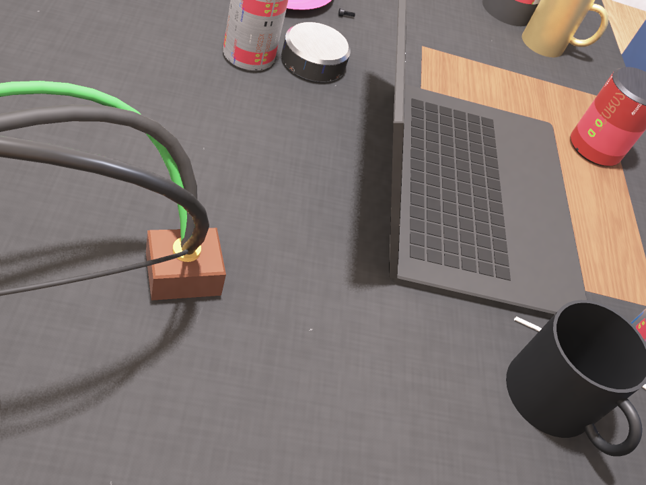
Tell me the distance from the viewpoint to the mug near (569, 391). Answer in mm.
Approx. 577 mm
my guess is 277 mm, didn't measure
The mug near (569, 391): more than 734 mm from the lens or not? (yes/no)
No
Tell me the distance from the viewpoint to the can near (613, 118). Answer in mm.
Approx. 849 mm
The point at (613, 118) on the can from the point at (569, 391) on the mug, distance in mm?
Approx. 418 mm
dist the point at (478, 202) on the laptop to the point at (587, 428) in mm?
Approx. 278 mm
